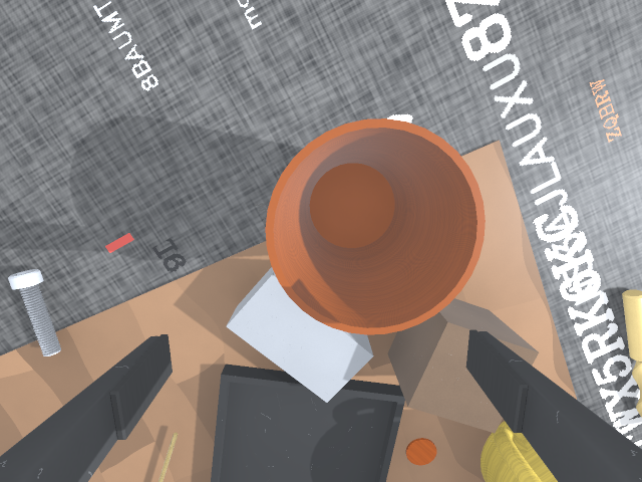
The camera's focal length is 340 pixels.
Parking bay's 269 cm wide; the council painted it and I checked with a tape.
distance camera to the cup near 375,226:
21.2 cm
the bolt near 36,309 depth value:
21.3 cm
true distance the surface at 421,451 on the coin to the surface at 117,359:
22.7 cm
